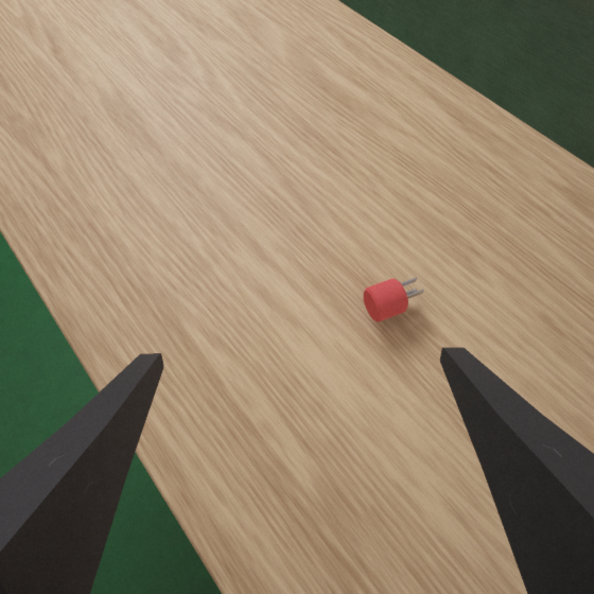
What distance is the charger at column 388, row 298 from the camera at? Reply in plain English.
In camera coordinates, the charger at column 388, row 298 has a depth of 13.2 inches.
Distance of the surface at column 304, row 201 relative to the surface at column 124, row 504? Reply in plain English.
As the crow flies, the surface at column 124, row 504 to the surface at column 304, row 201 is 41.5 inches.
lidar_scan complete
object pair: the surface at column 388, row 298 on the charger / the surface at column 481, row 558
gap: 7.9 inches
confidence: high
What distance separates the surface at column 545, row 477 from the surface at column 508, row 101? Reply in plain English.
As the crow flies, the surface at column 545, row 477 to the surface at column 508, row 101 is 31.7 inches.
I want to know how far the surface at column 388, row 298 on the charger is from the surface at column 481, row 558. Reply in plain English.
Going straight from the surface at column 388, row 298 on the charger to the surface at column 481, row 558 covers 7.9 inches.
